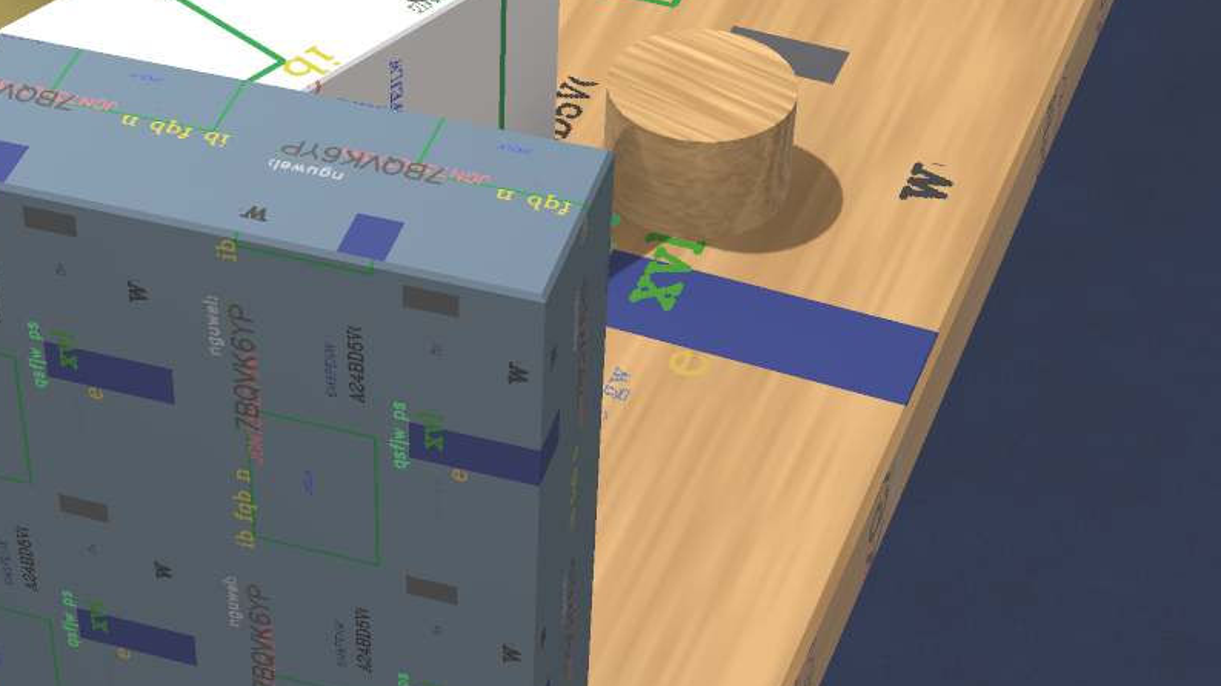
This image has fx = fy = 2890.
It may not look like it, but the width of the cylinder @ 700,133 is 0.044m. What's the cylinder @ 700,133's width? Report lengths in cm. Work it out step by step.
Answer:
Physical size = 4.4 cm, as given
There's nothing to calculate: the width is 4.4 cm.
